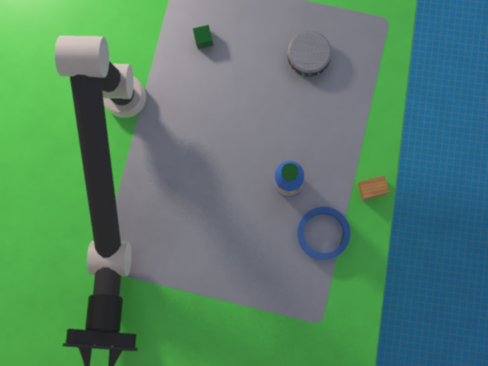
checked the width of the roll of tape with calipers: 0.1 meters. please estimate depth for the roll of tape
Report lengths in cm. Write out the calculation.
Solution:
Actual size ≈ 10.0 cm (your figure)
Endpoints: (305, 214), (342, 251)
Size in pixels = √((342 - 305)² + (251 - 214)²) = 52 px
Focal length ≈ 710 px
Depth = focal length · actual size / size in pixels = 710 · 10.0 / 52 = 136.5 cm
